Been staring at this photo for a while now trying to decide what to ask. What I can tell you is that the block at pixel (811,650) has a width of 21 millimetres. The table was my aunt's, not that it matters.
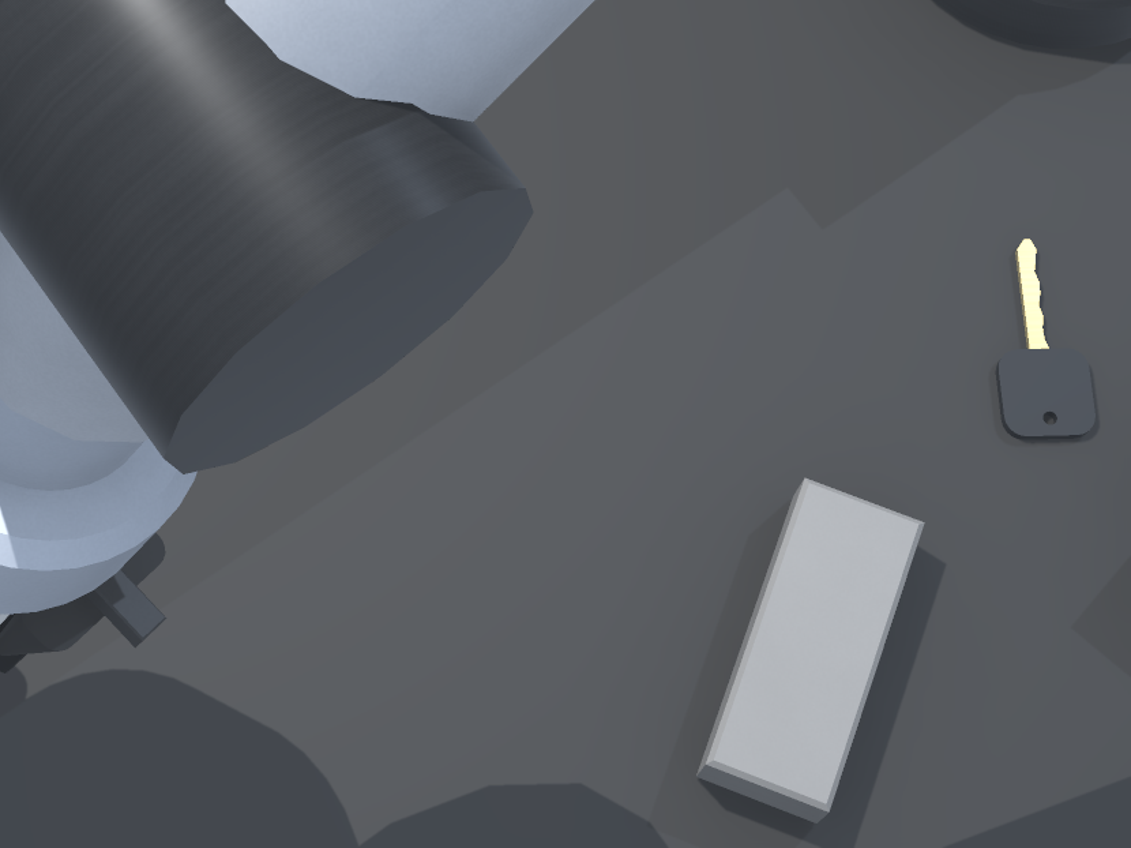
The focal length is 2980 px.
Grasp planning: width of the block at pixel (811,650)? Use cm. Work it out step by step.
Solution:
Actual size = 2.1 cm (your figure)
Answer: 2.1 cm
